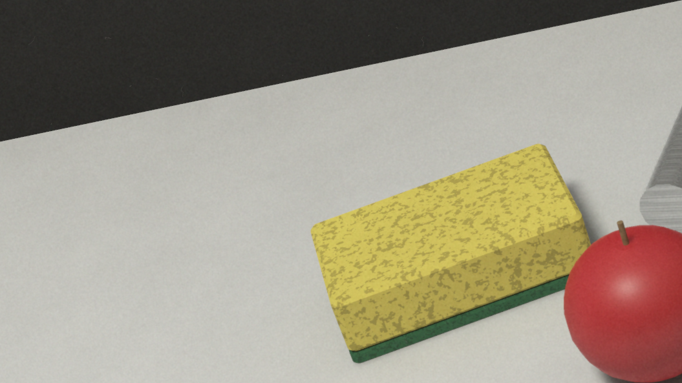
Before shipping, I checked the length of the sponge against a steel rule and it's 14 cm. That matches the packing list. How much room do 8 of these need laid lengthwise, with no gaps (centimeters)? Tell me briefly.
That comes to 112 cm.

